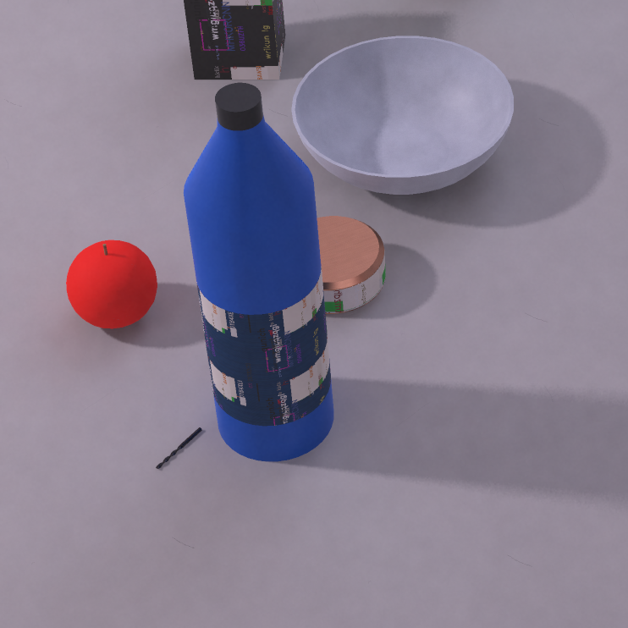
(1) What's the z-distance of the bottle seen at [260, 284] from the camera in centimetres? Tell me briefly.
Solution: I'd say 134 centimeters.
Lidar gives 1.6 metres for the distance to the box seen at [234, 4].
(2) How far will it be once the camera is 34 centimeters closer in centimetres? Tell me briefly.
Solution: That comes to 126 centimeters.
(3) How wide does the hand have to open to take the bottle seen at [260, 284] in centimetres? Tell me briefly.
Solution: 8 centimeters
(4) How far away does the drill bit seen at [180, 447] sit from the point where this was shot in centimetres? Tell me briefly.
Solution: 136 centimeters.
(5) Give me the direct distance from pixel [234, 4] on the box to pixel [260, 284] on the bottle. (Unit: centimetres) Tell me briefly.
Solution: It comes to 43 centimeters.
